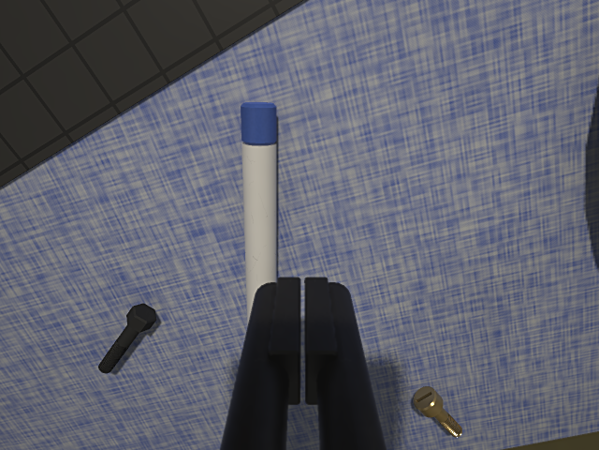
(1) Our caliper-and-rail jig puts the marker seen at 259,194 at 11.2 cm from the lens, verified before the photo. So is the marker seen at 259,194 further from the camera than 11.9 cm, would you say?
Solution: No.
